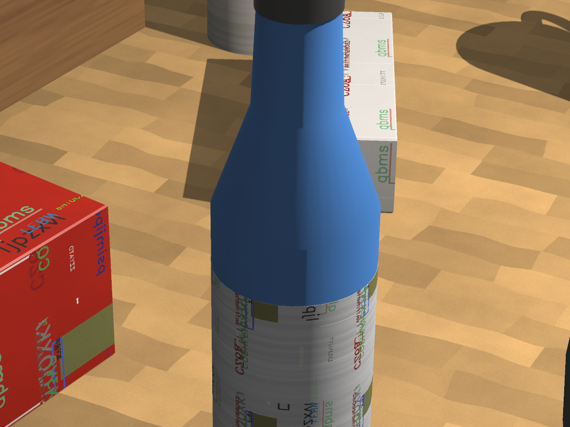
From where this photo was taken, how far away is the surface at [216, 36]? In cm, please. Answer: 102.3 centimetres
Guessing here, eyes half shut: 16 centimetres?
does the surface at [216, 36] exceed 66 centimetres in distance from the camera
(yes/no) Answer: yes
